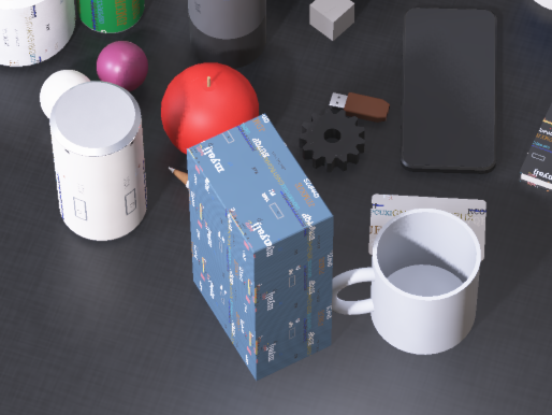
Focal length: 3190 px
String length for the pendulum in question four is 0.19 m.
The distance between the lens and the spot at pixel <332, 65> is 2.47 m.
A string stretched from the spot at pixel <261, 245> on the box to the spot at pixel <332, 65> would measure 0.33 m.
